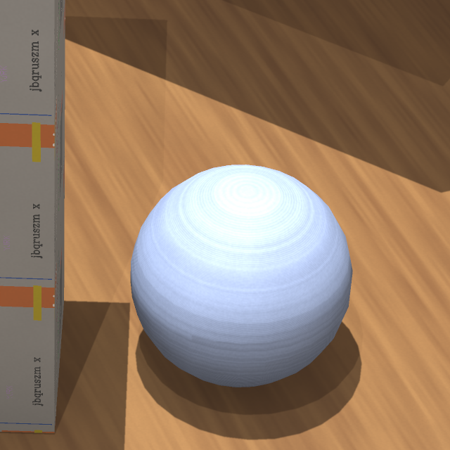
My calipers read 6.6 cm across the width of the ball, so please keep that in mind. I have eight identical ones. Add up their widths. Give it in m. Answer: 0.528
